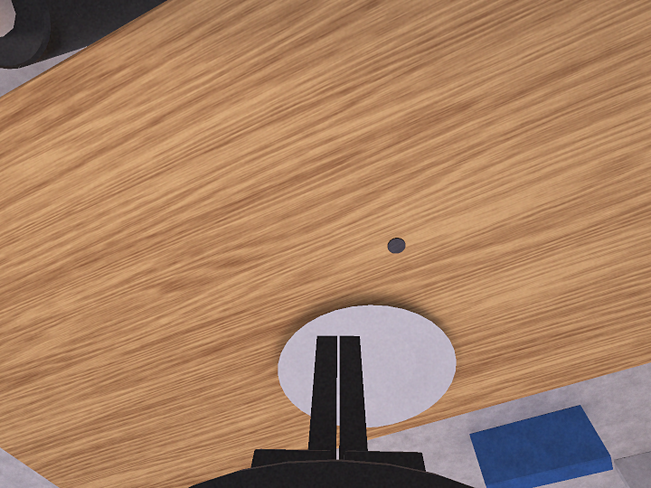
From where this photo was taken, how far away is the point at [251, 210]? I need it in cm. 43 cm
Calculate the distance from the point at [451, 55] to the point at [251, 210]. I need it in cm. 23 cm
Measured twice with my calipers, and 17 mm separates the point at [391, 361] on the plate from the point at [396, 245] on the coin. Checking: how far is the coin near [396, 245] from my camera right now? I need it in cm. 46 cm
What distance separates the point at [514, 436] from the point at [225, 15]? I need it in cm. 187 cm
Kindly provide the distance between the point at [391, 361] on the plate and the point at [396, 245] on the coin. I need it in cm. I think there's been a mix-up: it looks like 17 cm, not 17 mm.
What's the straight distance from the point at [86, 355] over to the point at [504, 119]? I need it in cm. 55 cm
